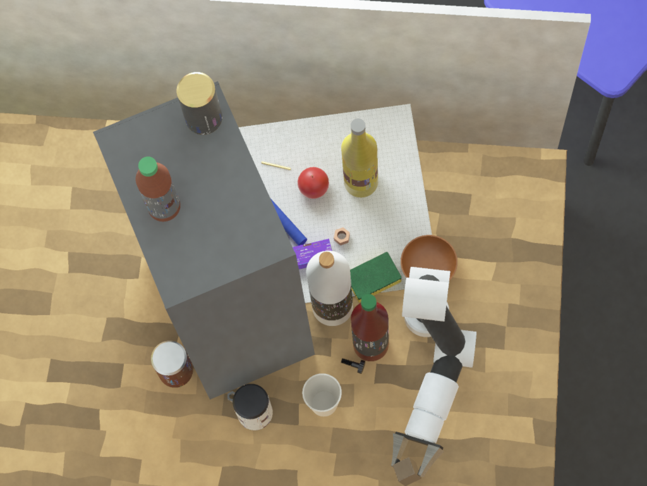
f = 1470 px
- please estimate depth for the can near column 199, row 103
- 249 cm
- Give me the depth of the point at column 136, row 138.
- 261 cm
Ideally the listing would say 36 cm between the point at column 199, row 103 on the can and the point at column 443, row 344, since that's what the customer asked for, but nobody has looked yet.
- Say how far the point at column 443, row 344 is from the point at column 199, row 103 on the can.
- 74 cm
